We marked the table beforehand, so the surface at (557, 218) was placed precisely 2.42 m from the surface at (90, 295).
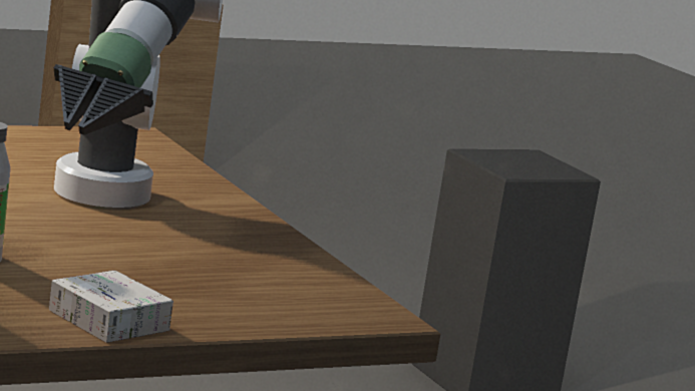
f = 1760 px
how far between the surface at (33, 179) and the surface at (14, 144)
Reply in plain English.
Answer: 0.16 m
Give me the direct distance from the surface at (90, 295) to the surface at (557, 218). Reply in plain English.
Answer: Straight line: 2.42 m.
